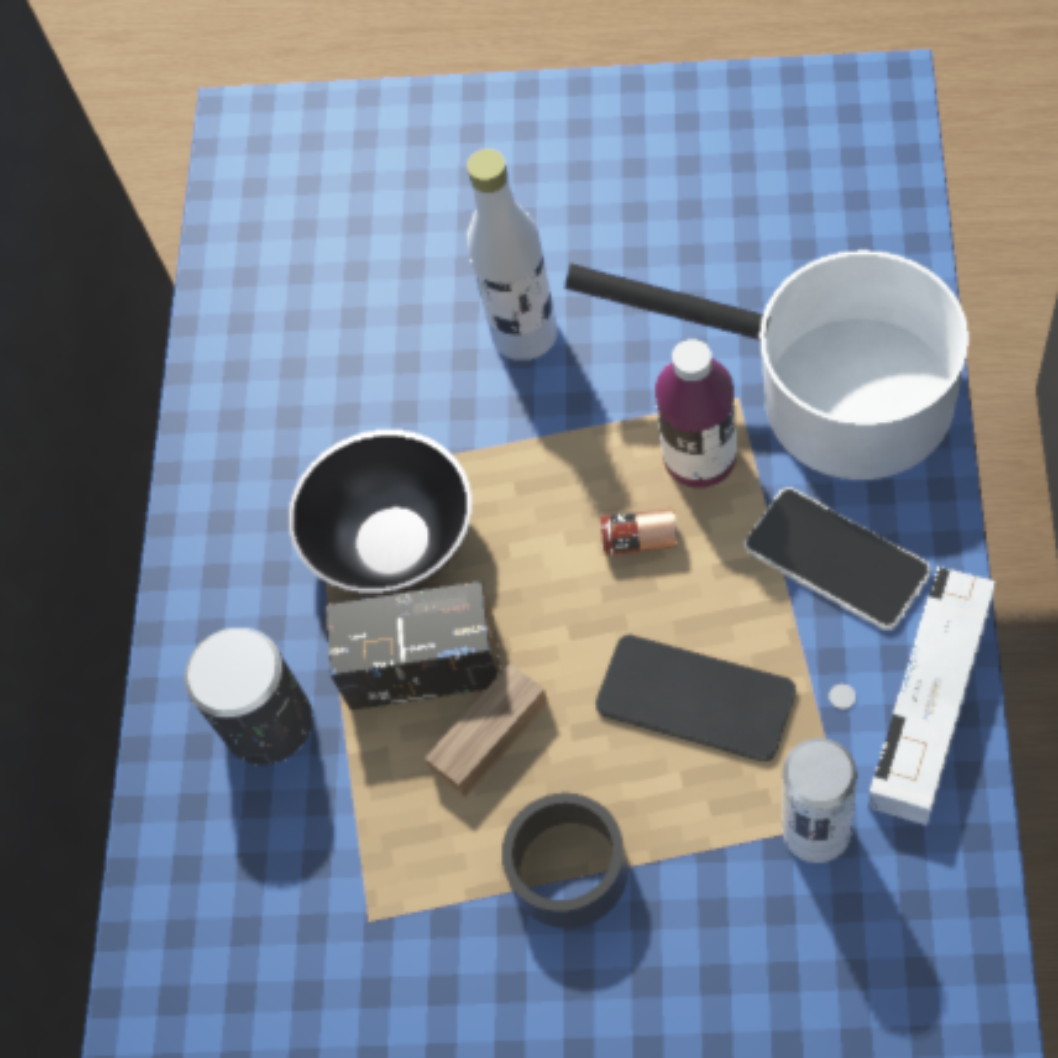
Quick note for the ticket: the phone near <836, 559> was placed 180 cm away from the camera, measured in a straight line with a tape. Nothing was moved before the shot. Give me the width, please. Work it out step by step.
Depth = 180.0 cm (given)
Edges: (818, 591), (856, 524)
Apparent span = √((856 − 818)² + (591 − 524)²) = 77 px
Focal length ≈ 1800 px
Real span = depth × apparent span ÷ focal length = 180.0 × 77 ÷ 1800 = 7.7 cm
